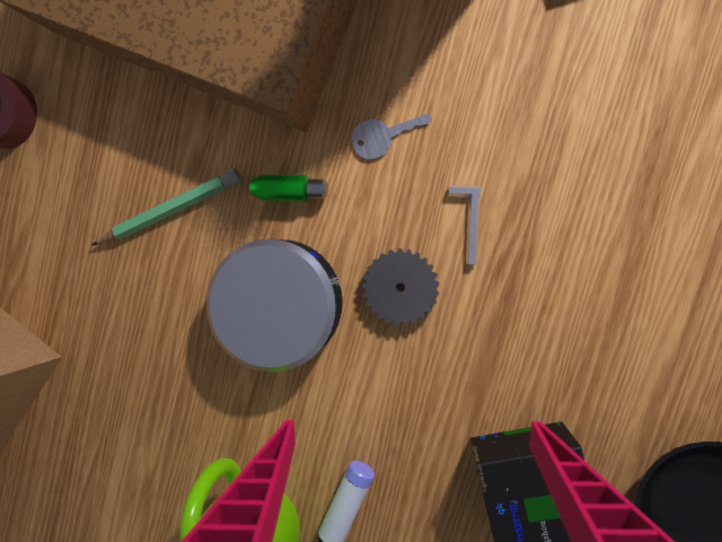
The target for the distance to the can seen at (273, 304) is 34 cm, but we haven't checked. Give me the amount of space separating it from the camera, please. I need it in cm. 30.4 cm.
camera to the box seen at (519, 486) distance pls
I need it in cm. 28.3 cm.
